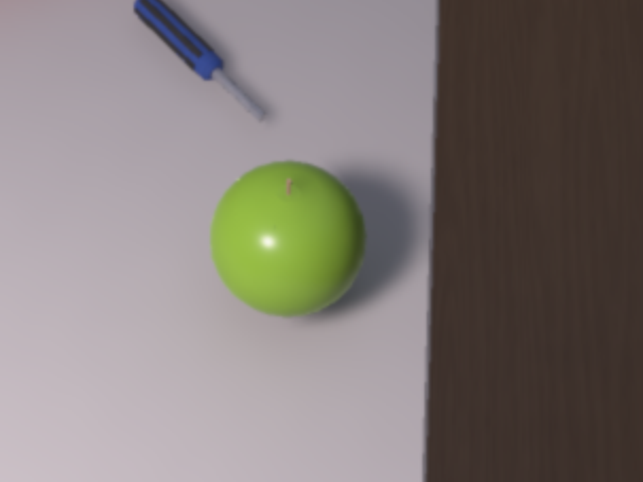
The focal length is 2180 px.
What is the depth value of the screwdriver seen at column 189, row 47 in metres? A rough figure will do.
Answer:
1.26m
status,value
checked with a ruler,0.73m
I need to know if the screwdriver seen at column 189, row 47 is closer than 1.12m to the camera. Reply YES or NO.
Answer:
YES
